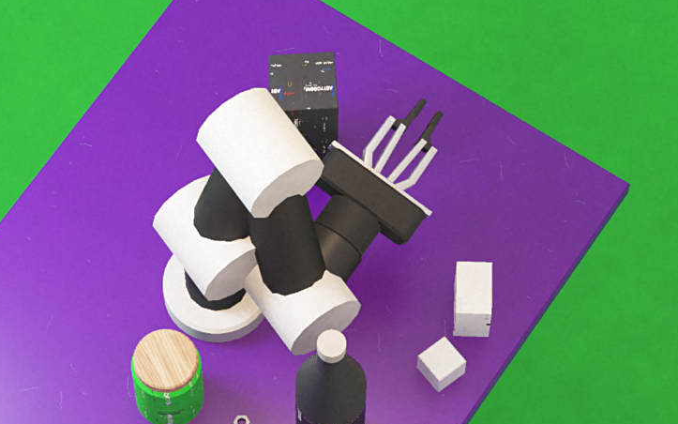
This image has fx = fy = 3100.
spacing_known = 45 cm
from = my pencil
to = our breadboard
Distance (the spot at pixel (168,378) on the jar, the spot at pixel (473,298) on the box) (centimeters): 36
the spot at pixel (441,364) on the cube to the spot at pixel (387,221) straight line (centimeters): 18
